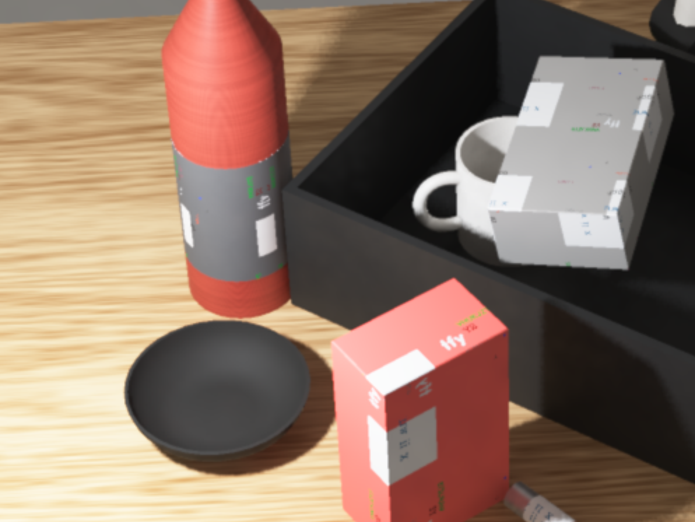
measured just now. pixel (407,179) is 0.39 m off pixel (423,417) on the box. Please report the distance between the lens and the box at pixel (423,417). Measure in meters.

That's 1.78 m.

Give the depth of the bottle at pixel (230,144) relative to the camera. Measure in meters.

That's 1.92 m.

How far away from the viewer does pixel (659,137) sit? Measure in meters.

That's 1.99 m.

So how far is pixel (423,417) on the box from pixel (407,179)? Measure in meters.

Straight line: 0.39 m.

